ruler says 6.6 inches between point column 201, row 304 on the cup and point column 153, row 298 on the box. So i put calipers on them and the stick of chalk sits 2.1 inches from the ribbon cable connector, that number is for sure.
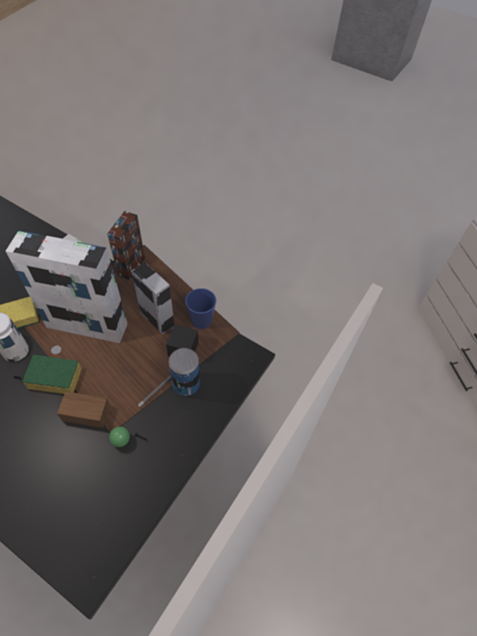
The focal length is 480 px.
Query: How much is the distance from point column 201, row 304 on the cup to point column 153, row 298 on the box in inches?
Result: 6.6
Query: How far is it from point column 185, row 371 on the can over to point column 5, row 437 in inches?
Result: 17.2
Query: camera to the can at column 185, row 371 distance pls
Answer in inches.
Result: 41.1
